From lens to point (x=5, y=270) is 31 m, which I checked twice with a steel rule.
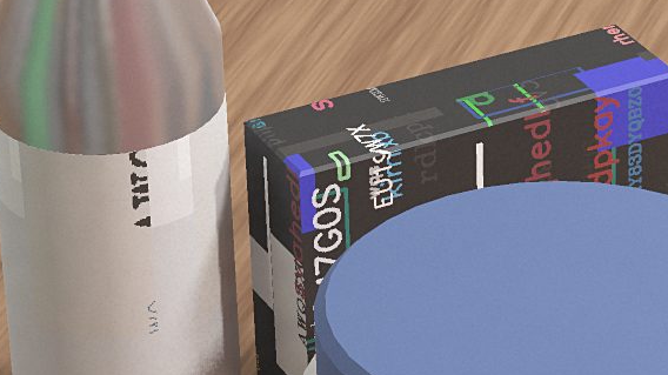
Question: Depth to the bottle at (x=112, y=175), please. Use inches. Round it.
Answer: 30 inches

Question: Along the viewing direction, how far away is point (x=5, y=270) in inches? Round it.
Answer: I think there's been a mix-up: it looks like 31 inches, not 31 m.

